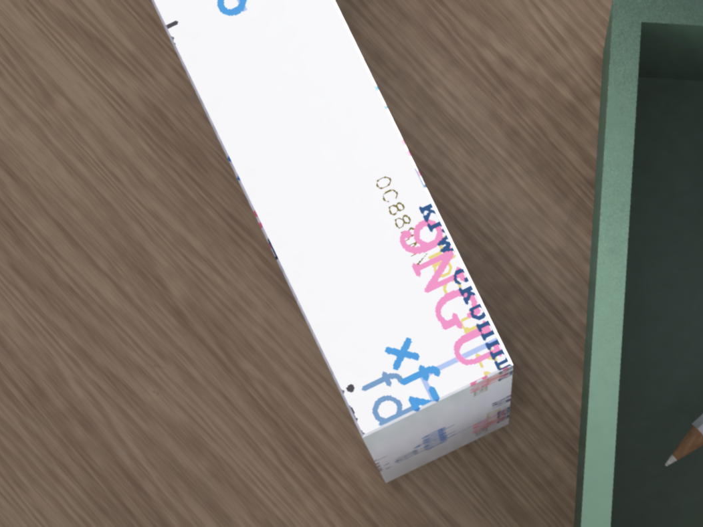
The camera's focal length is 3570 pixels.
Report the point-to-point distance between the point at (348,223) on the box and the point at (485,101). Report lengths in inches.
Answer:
About 10.9 inches apart.
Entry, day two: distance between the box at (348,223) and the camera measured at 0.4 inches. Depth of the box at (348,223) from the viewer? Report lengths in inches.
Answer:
It looks closer to 44.8 inches, so I'd double-check that 0.4 inches.
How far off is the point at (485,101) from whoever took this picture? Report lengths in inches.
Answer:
Roughly 55.3 inches.
